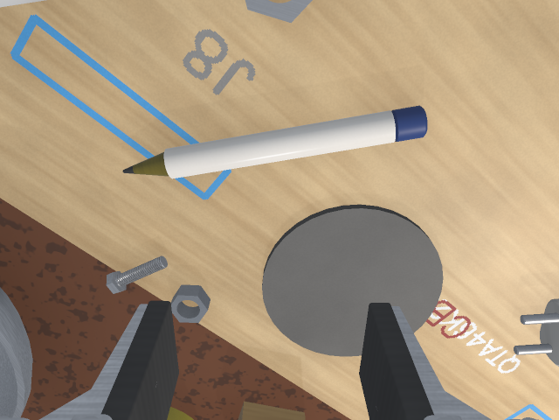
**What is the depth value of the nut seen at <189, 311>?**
7.9 in

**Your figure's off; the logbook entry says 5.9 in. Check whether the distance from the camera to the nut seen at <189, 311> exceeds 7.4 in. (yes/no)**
no

